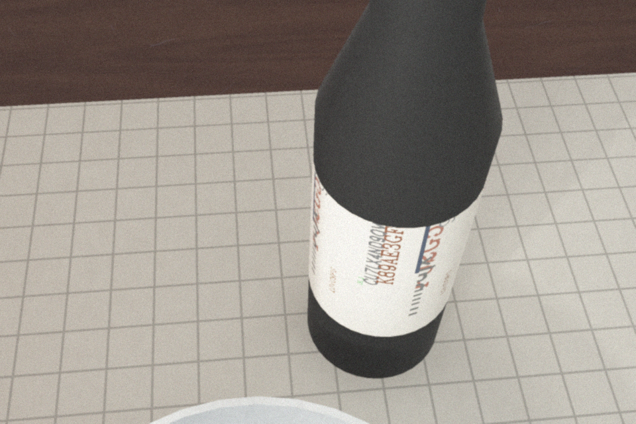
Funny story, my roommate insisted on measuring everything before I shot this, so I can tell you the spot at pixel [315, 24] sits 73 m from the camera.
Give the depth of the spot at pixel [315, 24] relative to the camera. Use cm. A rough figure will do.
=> It looks closer to 73cm, so I'd double-check that 73 m.
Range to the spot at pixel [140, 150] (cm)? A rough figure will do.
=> 42cm
